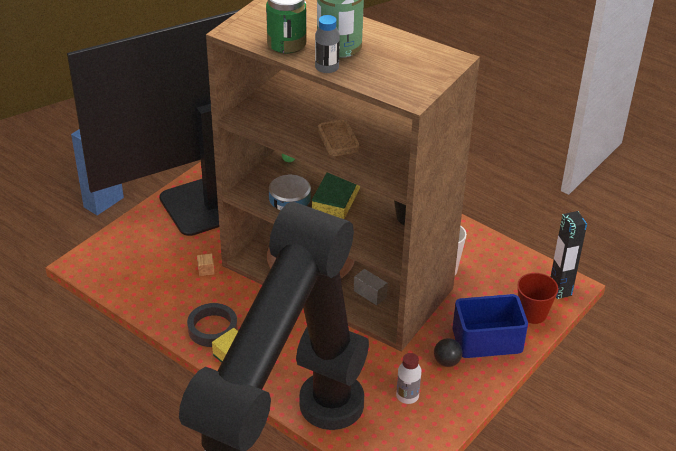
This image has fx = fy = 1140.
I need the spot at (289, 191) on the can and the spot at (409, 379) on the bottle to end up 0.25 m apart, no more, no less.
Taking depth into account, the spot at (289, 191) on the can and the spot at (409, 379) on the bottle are 0.45 m apart.
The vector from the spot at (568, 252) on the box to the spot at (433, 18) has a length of 2.75 m.
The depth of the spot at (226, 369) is 1.68 m.
